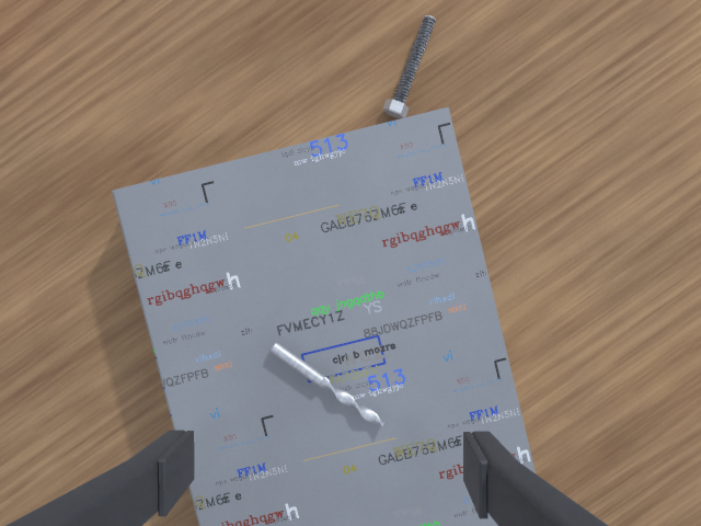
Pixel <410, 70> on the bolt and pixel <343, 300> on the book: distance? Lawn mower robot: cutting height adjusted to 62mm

104mm.

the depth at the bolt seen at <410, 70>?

252mm.

